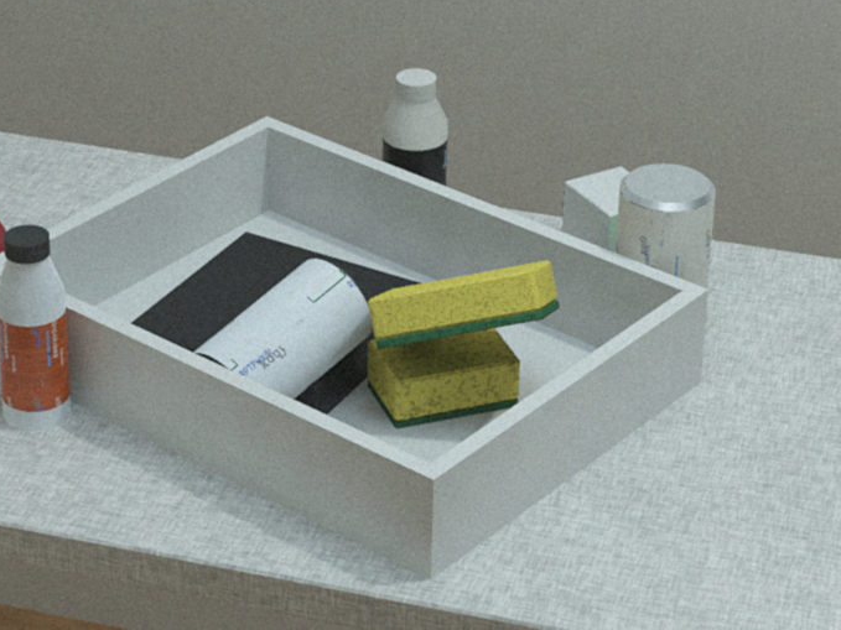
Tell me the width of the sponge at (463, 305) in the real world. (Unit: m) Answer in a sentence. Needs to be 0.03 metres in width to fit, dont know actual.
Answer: The sponge at (463, 305) measures 0.04 metres across.
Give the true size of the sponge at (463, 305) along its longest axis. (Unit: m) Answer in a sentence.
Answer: The true length of the sponge at (463, 305), not its pixel size, is 0.13 metres.
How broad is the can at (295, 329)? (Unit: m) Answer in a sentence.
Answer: The can at (295, 329) measures 0.07 metres across.
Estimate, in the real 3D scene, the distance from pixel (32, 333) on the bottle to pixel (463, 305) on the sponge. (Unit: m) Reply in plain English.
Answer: Straight-line distance, pixel (32, 333) on the bottle to pixel (463, 305) on the sponge: 0.28 metres.
